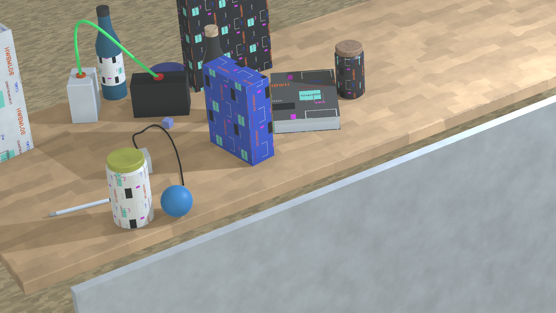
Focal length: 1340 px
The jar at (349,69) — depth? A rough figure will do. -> 3.1 m.
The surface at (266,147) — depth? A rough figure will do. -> 2.9 m.
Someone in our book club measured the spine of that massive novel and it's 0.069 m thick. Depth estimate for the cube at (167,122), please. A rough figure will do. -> 3.1 m.
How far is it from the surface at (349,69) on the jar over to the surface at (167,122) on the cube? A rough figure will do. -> 0.4 m.
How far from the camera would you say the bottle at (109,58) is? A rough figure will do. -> 3.1 m.
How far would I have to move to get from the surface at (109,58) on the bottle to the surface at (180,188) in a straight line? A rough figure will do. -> 0.5 m.
